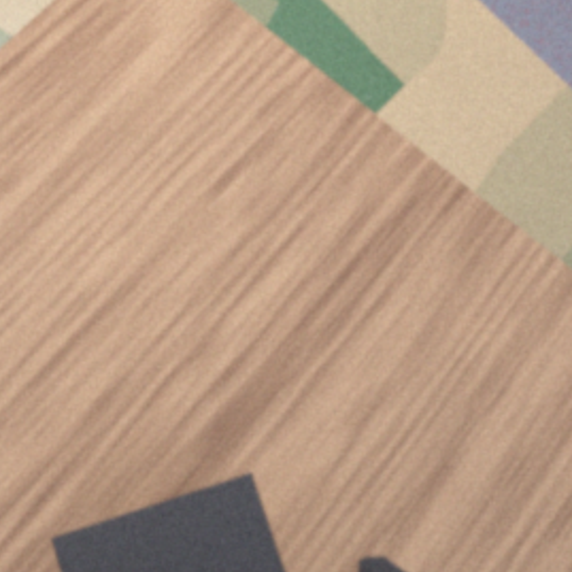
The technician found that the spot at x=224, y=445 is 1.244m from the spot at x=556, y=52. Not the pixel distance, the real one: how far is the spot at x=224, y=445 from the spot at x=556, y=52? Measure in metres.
1.244m.
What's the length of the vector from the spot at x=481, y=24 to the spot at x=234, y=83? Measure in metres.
0.105m.
